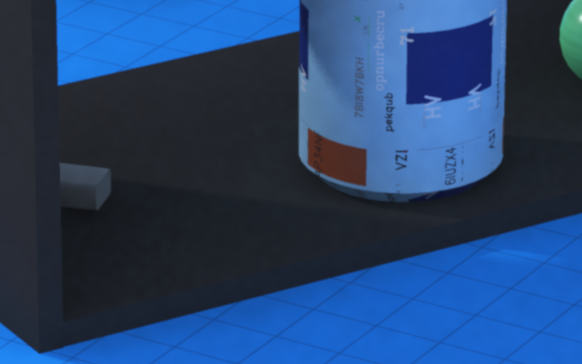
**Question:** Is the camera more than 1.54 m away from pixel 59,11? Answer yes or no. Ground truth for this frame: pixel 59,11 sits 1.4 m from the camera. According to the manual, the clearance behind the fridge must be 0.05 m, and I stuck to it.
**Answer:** no

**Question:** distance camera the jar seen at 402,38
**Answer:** 1.22 m

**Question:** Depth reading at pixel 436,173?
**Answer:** 1.24 m

